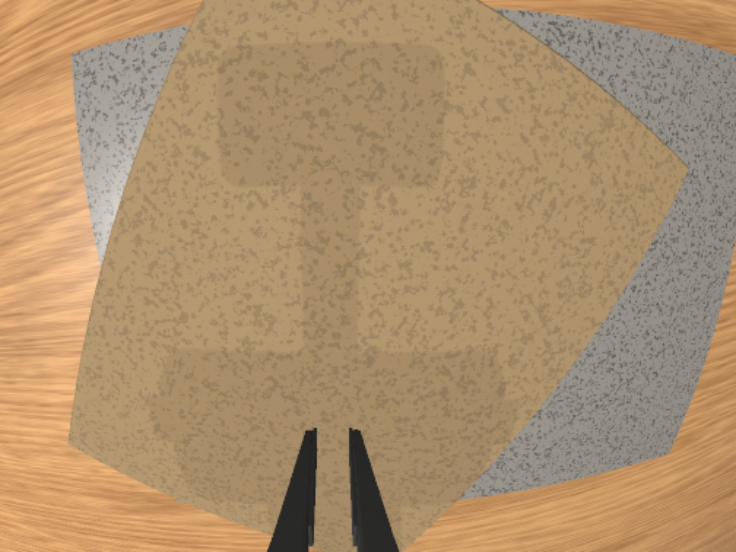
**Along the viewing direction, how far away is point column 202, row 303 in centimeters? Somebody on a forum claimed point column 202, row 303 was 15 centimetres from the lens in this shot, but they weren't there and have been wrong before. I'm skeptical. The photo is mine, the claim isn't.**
It's about 12.3 centimetres away.

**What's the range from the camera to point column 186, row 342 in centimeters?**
Somewhere near 12.8 centimetres.

